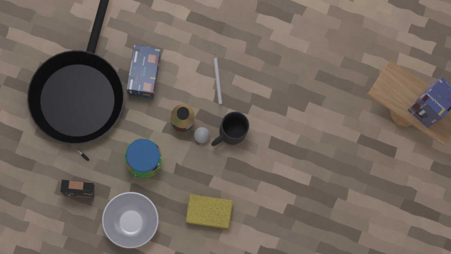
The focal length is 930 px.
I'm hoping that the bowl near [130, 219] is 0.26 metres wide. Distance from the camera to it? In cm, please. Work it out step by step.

Actual size: about 13.7 cm
Edges: (102, 220), (158, 220)
Apparent size = 158 - 102 = 56 px
Depth = focal length * actual size / apparent size = 930 * 13.7 / 56 = 227.5 cm
